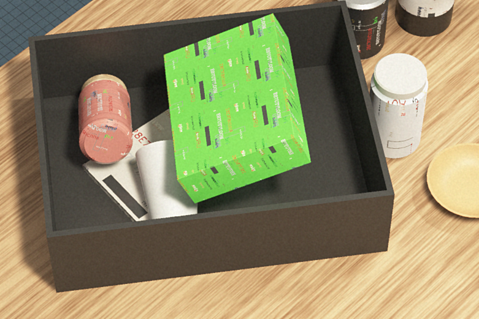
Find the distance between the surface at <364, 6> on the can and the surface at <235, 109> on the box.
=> about 0.26 metres
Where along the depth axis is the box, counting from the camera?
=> about 1.92 metres
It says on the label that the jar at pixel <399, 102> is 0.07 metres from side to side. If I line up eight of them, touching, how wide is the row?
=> 0.56 metres
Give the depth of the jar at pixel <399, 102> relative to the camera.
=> about 2.13 metres
